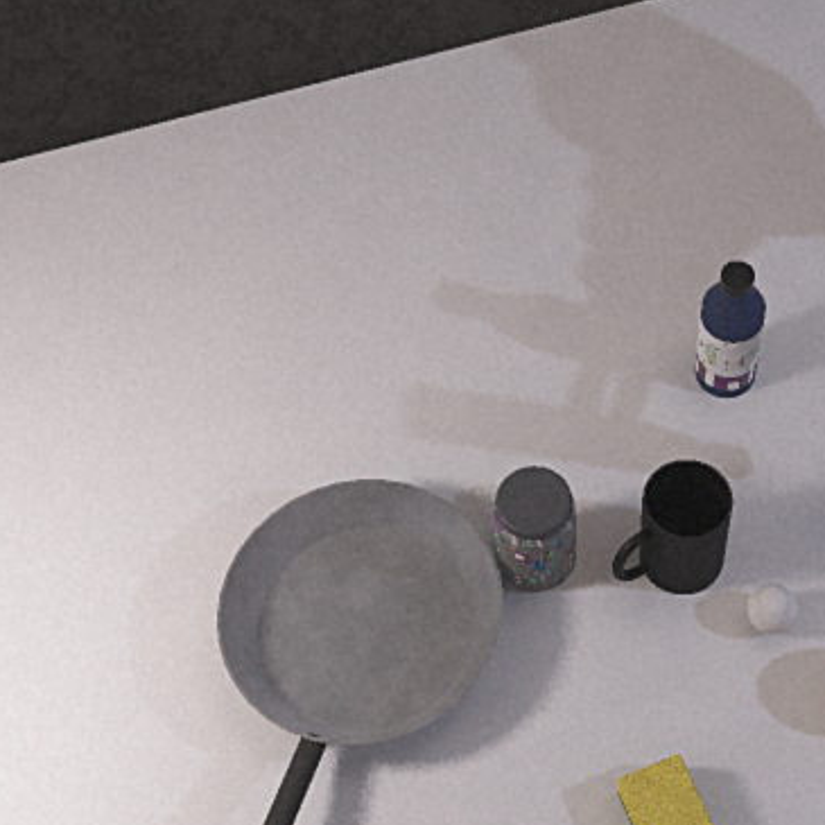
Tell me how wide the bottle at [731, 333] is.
0.05 metres.
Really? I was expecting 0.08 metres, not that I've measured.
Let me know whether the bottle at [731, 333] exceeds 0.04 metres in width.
Yep.
